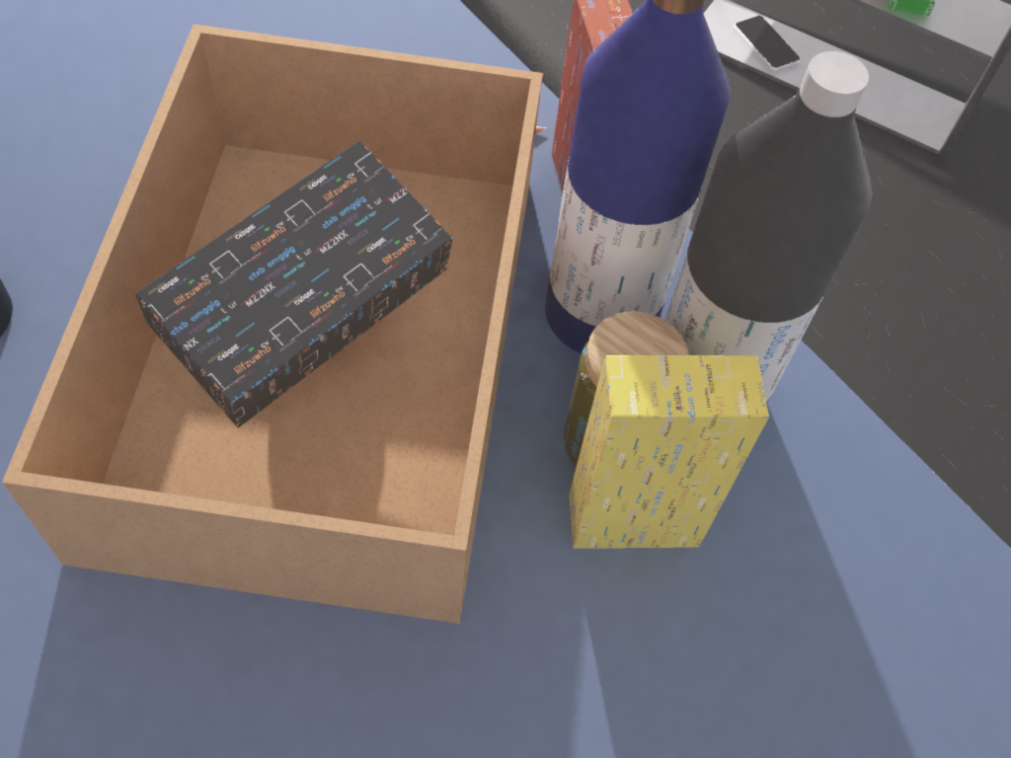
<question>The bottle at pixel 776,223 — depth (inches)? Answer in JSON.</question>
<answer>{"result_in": 23.2}</answer>
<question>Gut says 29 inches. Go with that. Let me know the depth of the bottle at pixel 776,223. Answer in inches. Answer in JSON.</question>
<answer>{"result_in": 23.2}</answer>
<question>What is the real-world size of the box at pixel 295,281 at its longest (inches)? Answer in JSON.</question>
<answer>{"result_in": 7.1}</answer>
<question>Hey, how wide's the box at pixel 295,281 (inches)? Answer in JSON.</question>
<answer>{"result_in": 4}</answer>
